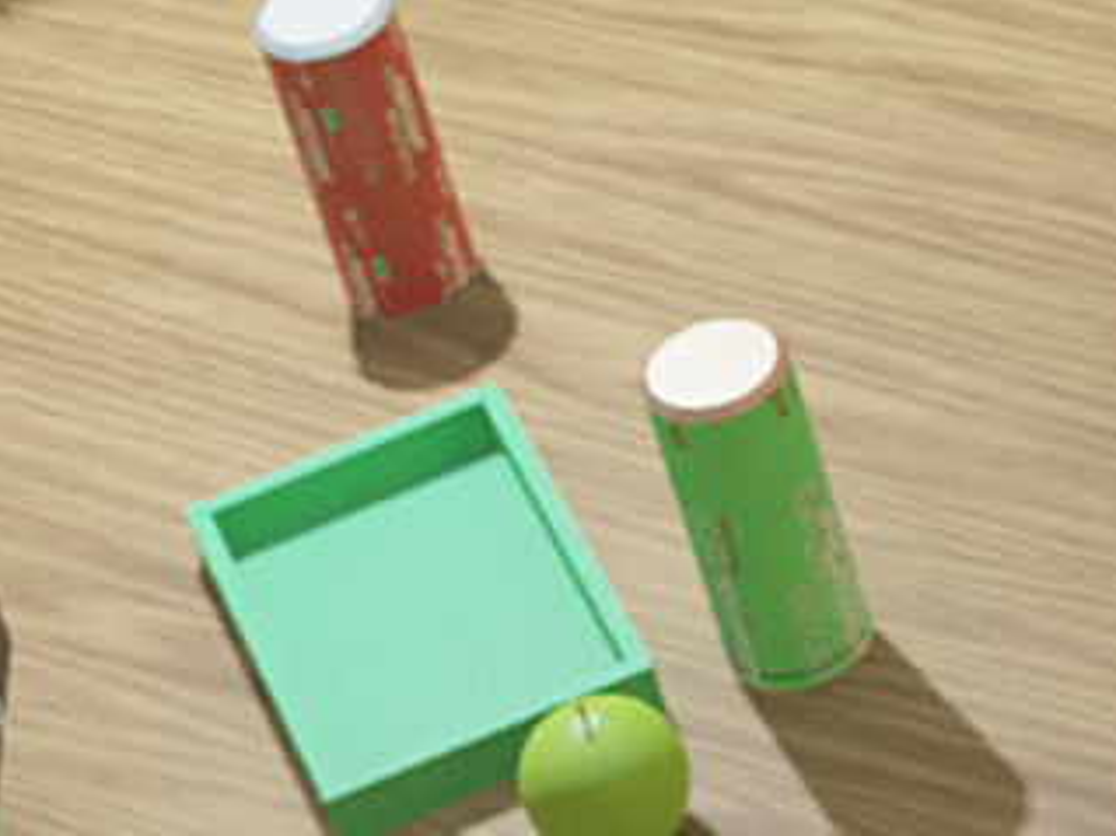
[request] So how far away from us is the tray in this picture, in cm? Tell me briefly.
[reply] 299 centimetres or so.
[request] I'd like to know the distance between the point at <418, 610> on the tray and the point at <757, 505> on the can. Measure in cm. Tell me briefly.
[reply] They're about 19 centimetres apart.
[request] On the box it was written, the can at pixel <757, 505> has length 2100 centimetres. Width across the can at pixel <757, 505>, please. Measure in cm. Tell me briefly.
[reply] I'd estimate 5 centimetres.
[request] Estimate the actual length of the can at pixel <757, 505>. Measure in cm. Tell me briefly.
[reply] Roughly 14 centimetres. The 2100 centimetres figure must have the wrong number or unit.
